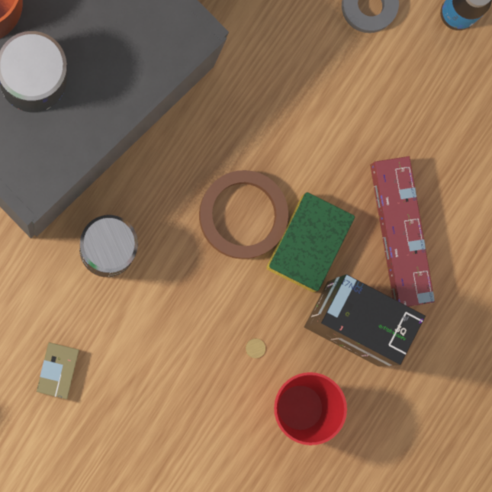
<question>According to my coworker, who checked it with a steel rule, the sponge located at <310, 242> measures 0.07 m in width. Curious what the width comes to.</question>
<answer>0.07 m</answer>
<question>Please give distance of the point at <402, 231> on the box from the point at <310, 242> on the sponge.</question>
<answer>About 0.11 m</answer>
